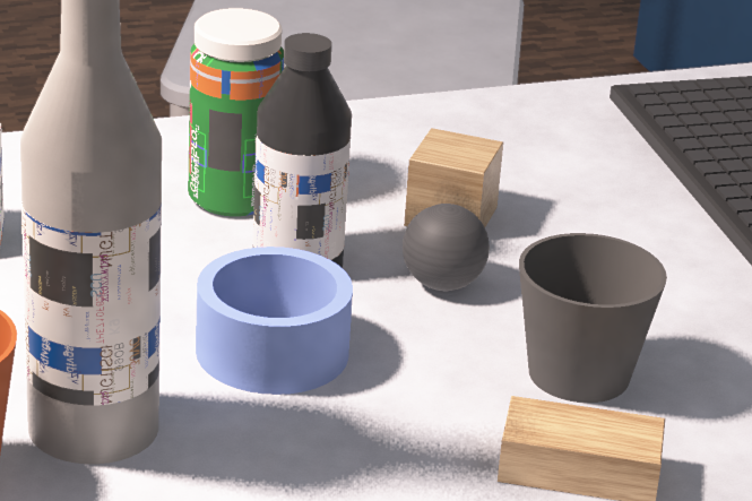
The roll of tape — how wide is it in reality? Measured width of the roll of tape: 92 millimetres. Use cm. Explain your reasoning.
Physical size = 9.2 cm (from the question)
There's nothing to calculate: the width is 9.2 cm.
